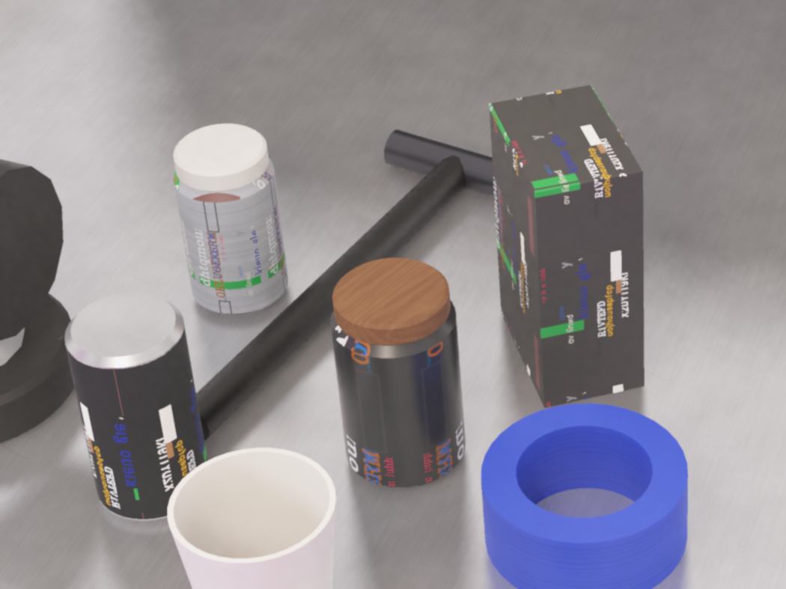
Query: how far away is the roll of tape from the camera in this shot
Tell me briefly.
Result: Relative to the camera, the roll of tape sits at a depth of 4.1 feet.
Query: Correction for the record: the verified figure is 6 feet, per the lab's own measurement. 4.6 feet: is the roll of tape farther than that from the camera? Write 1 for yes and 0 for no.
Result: 1
